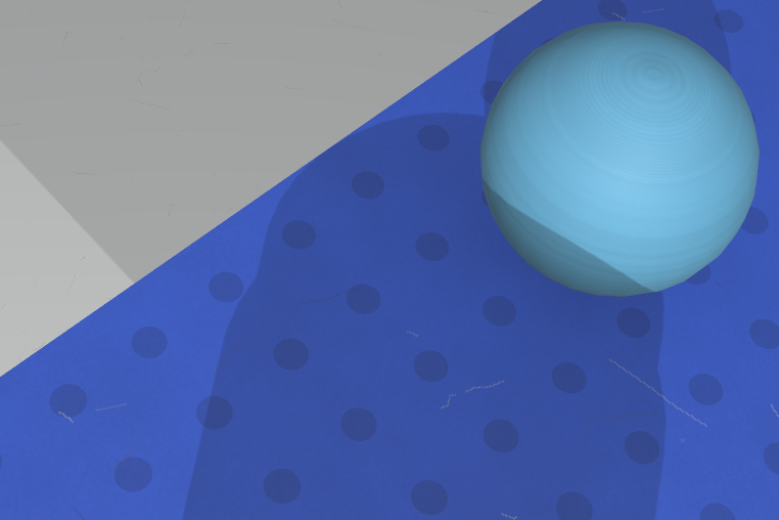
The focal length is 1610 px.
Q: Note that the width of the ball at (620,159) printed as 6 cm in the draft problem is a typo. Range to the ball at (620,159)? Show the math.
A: Real span: about 5.4 cm
Edges: (480, 159), (758, 159)
Span in pixels = 758 - 480 = 278 px
Depth = focal length * real span / span in pixels = 1610 * 5.4 / 278 = 31.3 cm
